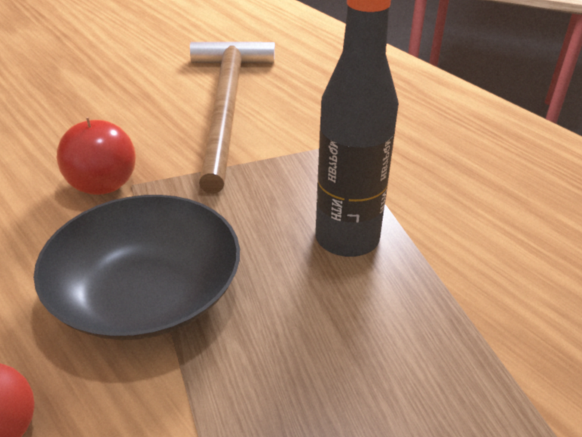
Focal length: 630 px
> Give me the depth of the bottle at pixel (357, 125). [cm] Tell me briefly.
47 cm from the camera.
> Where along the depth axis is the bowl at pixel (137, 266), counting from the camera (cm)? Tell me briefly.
I'd say 53.8 cm.
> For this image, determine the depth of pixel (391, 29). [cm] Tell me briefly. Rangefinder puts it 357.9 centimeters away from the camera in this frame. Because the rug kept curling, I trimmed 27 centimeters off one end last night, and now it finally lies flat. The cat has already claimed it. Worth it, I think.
The depth is 357.9 cm.
